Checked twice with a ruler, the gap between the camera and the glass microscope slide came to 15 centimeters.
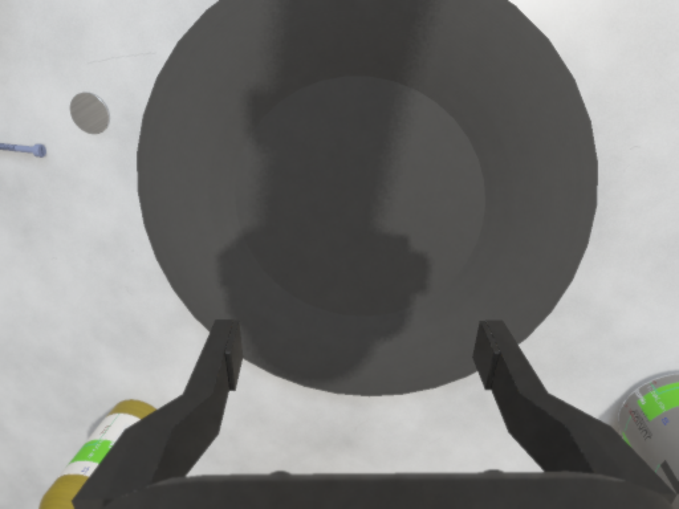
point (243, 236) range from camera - 28 centimeters.
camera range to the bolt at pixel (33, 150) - 27 centimeters.
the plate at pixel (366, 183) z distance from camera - 26 centimeters.
